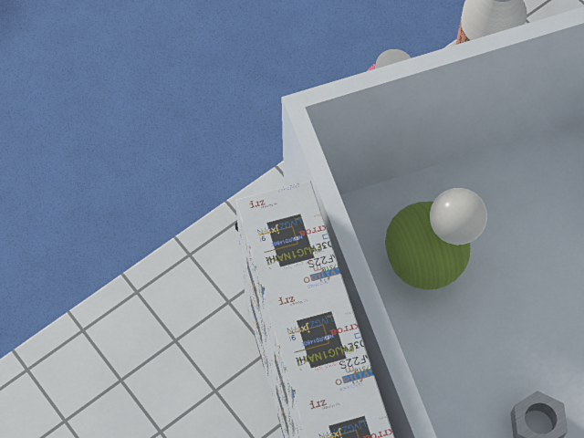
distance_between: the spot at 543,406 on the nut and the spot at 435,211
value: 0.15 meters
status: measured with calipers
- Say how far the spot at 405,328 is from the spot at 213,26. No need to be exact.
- 1.06 meters
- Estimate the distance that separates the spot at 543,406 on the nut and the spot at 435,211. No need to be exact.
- 0.15 meters
